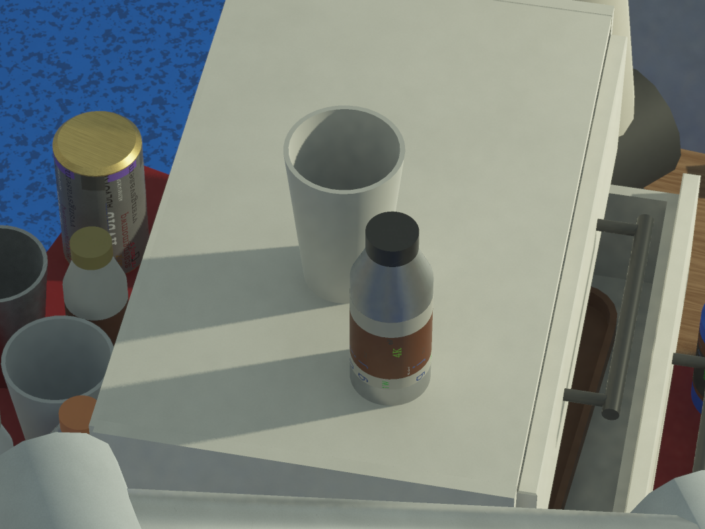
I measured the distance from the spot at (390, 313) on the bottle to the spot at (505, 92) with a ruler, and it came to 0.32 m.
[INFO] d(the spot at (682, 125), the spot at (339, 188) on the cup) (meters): 0.99
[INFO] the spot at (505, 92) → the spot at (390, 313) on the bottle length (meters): 0.32
